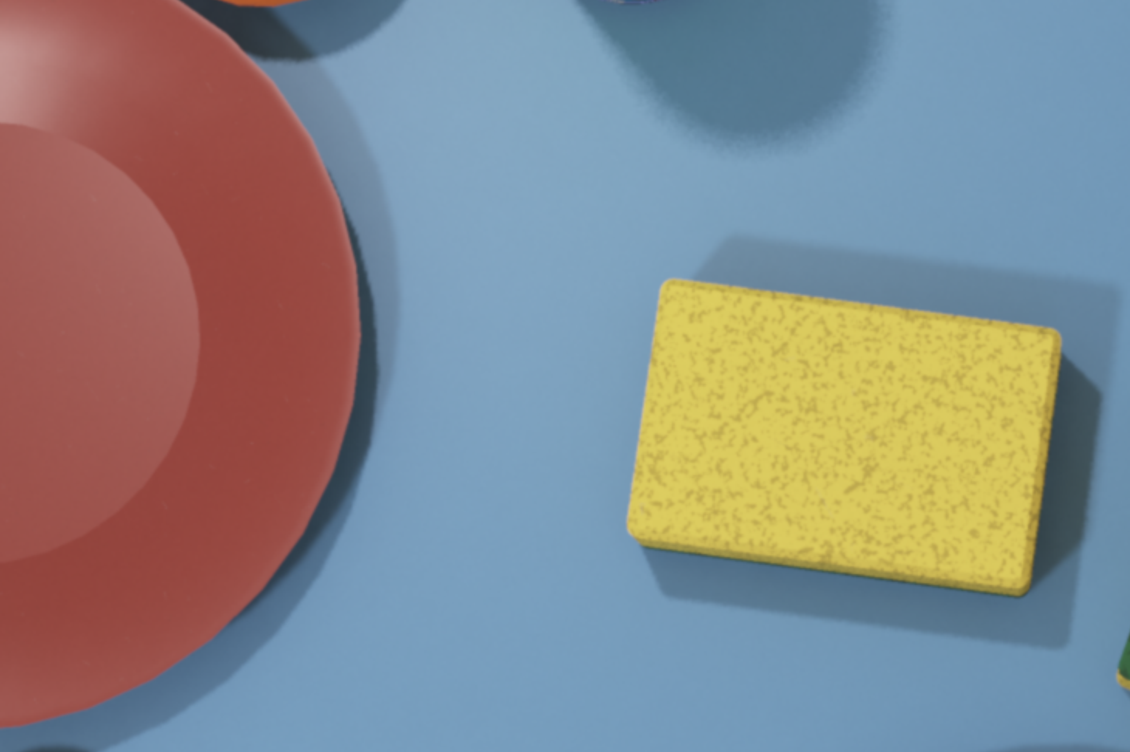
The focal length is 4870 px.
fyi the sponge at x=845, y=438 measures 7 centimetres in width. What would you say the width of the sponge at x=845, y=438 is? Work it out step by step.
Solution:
Real size ~ 7.0 cm, as given
Answer: 7.0 cm
